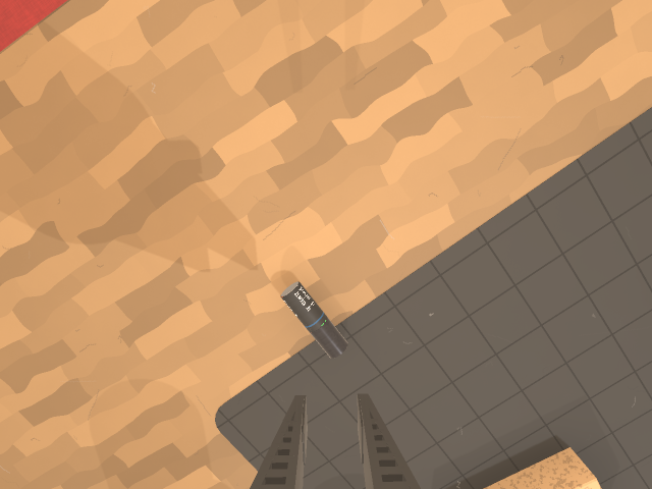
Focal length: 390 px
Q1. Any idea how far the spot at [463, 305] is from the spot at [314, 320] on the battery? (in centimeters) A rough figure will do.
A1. 9 centimetres

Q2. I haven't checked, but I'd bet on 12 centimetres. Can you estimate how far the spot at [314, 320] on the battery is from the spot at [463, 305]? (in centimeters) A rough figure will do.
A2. 9 centimetres

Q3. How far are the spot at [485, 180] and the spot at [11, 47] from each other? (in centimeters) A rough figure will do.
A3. 27 centimetres

